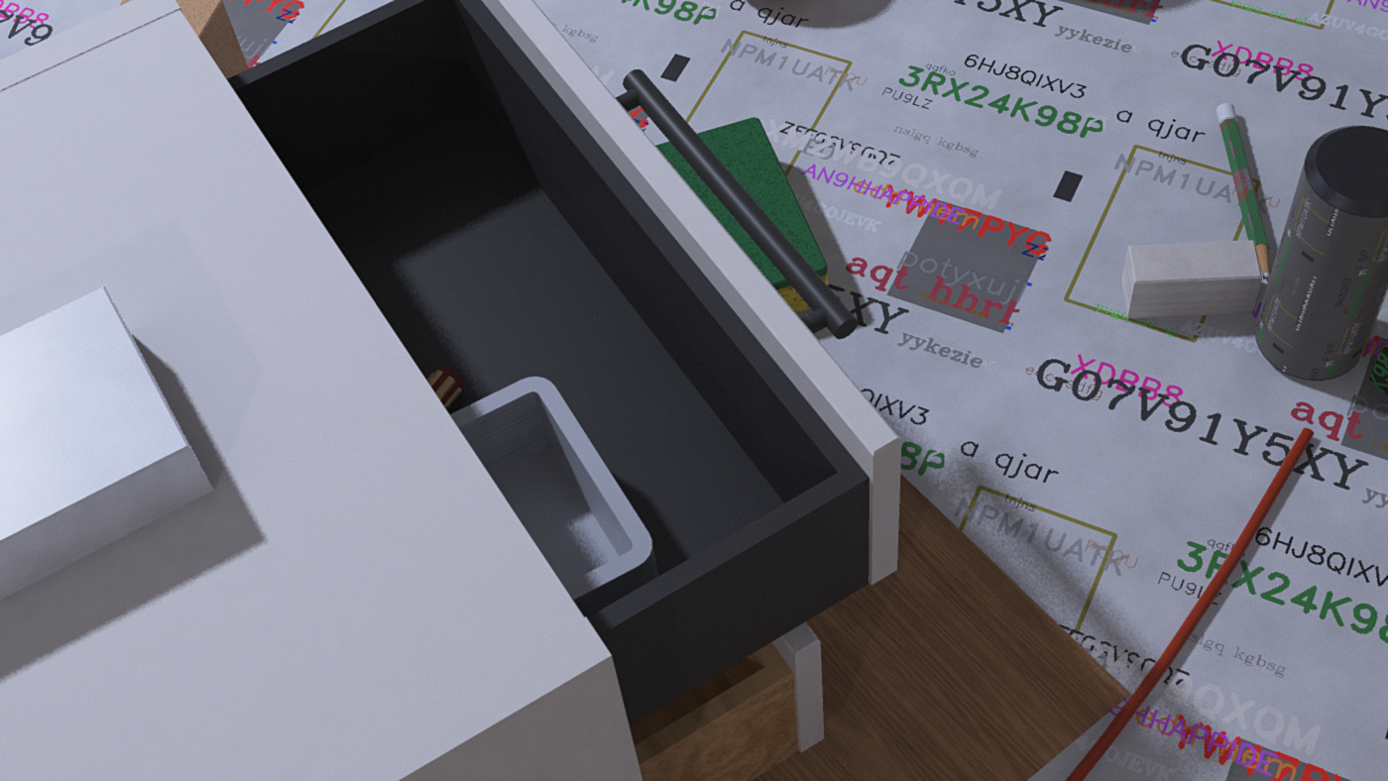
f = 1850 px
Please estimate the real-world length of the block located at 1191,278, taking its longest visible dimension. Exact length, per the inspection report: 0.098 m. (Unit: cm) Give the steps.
Real size ~ 9.8 cm (from the question)
So the length is 9.8 cm.
